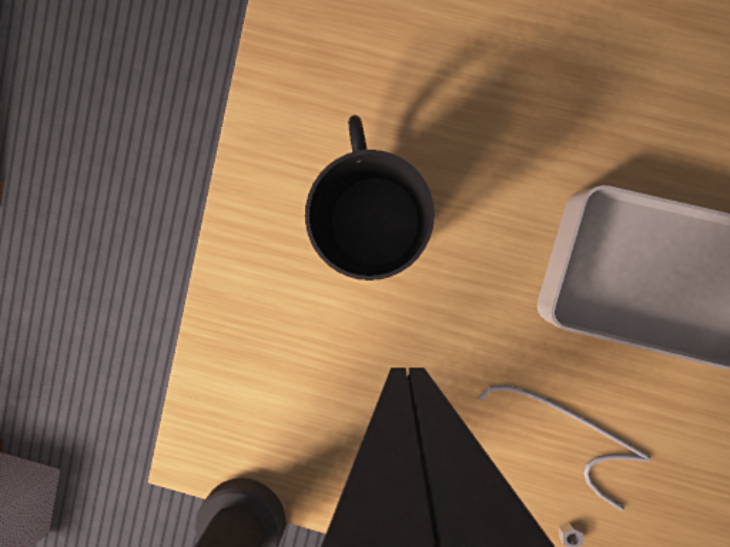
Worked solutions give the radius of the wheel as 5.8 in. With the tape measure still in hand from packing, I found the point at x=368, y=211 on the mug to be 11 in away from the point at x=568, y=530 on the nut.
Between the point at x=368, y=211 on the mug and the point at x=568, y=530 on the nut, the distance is 11 in.
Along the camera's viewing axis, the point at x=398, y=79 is 10.8 in out.
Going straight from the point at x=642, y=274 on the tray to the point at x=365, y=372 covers 8.3 in.
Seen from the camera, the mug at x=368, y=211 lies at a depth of 11.1 in.
